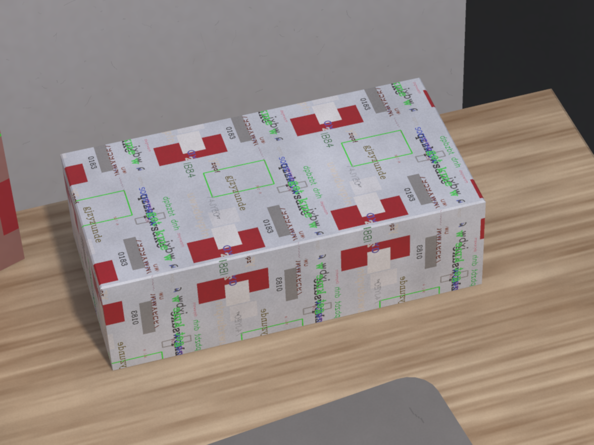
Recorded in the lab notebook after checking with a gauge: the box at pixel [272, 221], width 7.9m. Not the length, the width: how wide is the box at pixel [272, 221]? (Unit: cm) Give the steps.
7.9m can't be right, so I'll go by the picture.
Distance ~ 90.9 cm
Opposite edges: (254, 112), (304, 325)
Apparent size = sqrt((304 - 254)**2 + (325 - 112)**2) = 219 px
Focal length ~ 1890 px
True size = distance * apparent size / focal length = 90.9 * 219 / 1890 = 10.5 cm
